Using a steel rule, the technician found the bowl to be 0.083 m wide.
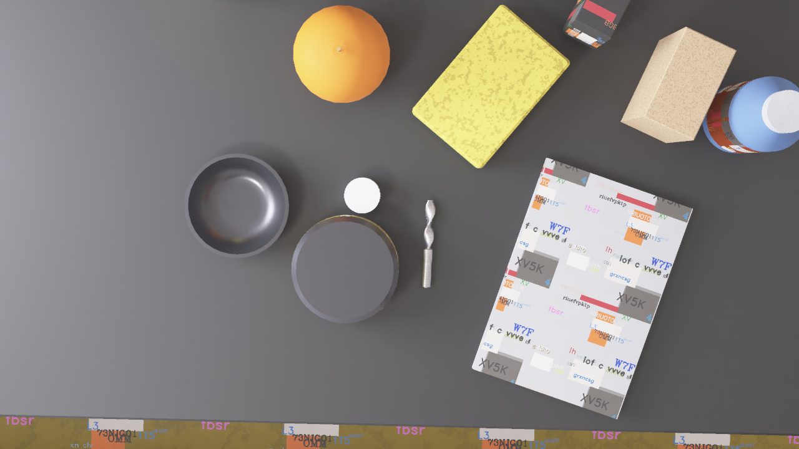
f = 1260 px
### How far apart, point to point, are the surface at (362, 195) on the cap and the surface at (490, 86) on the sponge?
0.133 m

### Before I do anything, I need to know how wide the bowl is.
0.083 m

